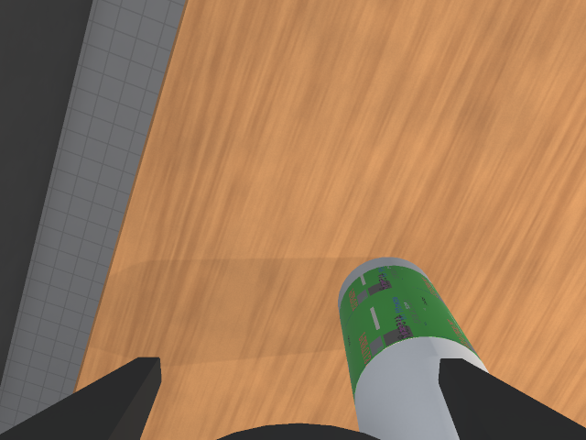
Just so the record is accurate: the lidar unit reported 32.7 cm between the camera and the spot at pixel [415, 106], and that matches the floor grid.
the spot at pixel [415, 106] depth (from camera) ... 32.7 cm.
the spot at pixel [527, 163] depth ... 33.6 cm.
